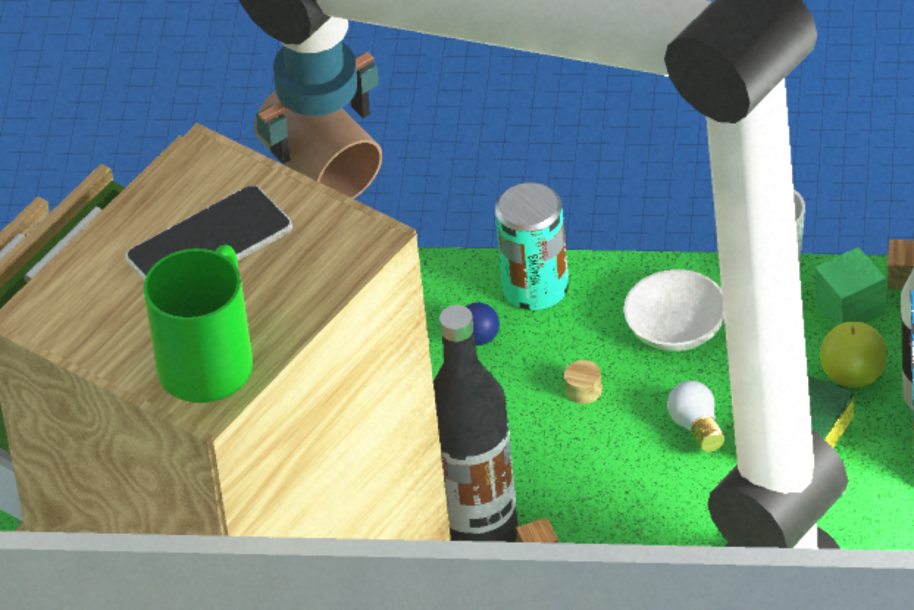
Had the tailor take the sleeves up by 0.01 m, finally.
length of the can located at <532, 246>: 0.13 m
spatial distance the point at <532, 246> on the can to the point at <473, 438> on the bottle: 0.33 m
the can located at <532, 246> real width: 0.07 m
